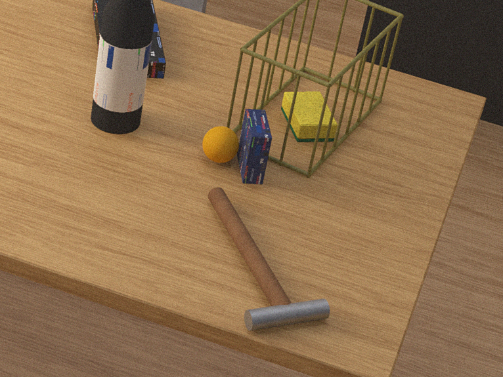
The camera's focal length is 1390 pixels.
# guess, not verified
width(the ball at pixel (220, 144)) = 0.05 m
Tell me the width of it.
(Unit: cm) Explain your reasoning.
Distance from the camera ≈ 204.7 cm
Edge pixels: (202, 144), (238, 144)
Apparent size = 238 - 202 = 36 px
True size = distance from the camera · apparent size / focal length = 204.7 · 36 / 1390 = 5.3 cm
